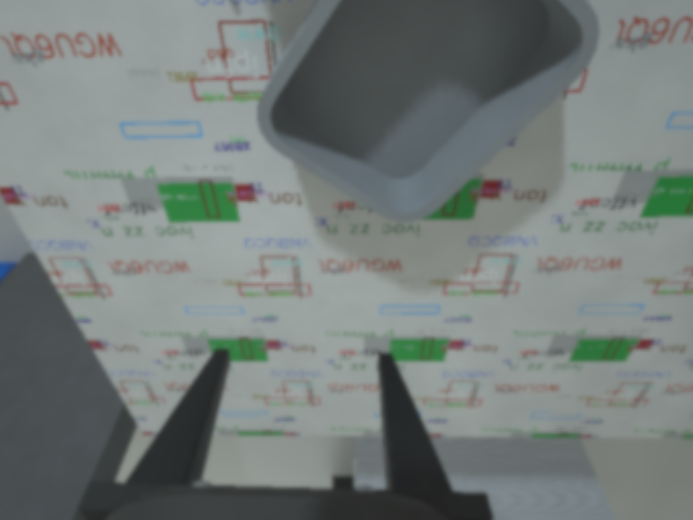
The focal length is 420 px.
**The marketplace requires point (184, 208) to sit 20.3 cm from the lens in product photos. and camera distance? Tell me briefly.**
I'd estimate 29.7 cm.

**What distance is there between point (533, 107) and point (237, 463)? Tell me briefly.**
About 286.4 cm.

